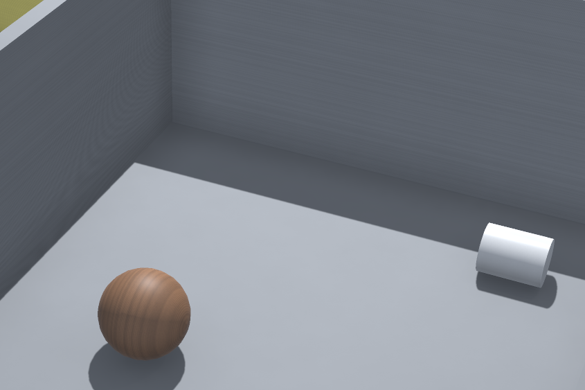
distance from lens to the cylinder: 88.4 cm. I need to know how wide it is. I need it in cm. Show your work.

Distance = 88.4 cm, as given
Edge pixels: (508, 278), (520, 231)
Size in the image = √((520 - 508)² + (278 - 231)²) = 49 px
Focal length ≈ 1270 px
True size = distance × size in the image / focal length = 88.4 × 49 / 1270 = 3.4 cm
